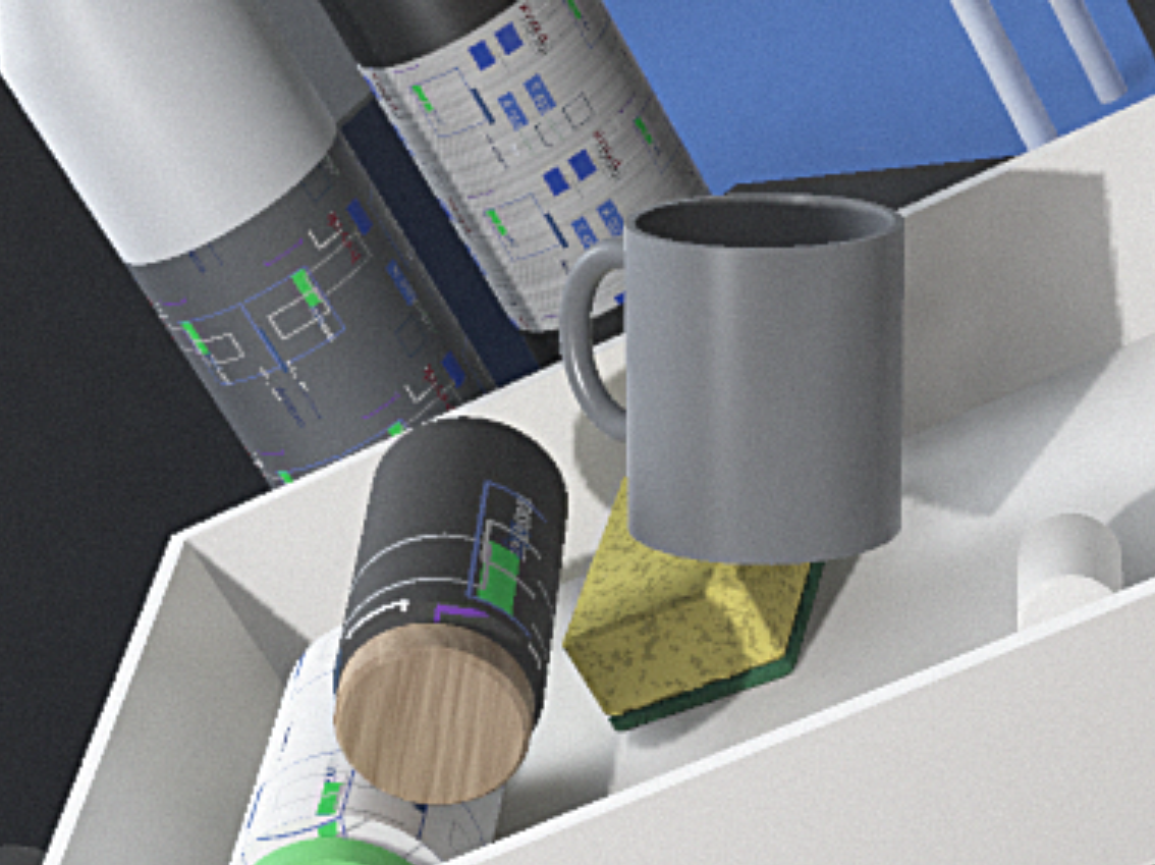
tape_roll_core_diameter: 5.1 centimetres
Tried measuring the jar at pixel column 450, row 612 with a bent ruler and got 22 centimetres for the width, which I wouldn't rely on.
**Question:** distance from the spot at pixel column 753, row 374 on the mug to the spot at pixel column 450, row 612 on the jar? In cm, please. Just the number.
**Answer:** 11.4

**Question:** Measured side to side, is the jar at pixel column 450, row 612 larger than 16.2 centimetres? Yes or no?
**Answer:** No

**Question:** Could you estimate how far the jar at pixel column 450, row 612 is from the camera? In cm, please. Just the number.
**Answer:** 106.9

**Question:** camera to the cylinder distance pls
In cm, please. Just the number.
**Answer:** 106.8

